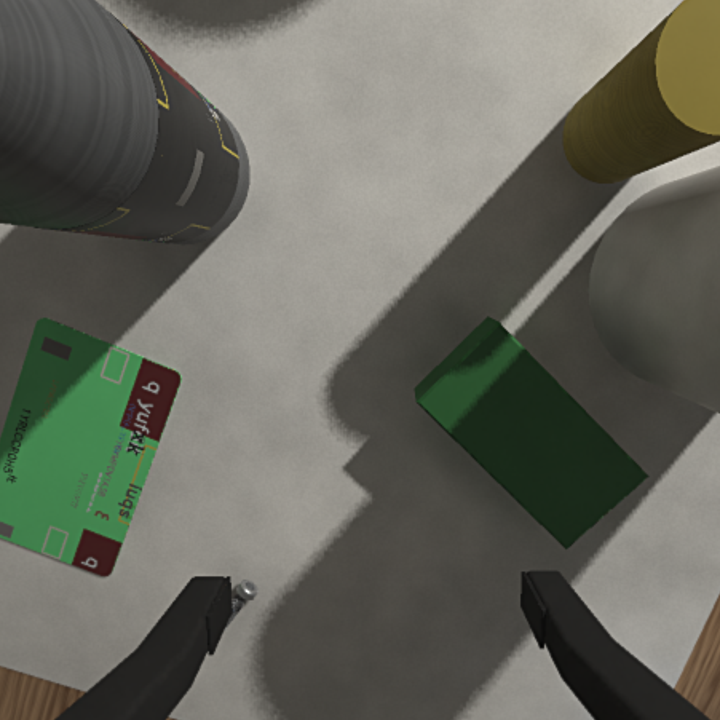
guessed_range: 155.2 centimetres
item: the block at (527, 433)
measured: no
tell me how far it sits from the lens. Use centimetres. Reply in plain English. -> The block at (527, 433) is at a depth of 19.6 centimetres.
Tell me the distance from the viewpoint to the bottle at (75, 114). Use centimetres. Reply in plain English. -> The camera is separated from the bottle at (75, 114) by 11.2 centimetres.
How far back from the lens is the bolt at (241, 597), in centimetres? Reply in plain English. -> Seen from the camera, the bolt at (241, 597) lies at a depth of 23.1 centimetres.
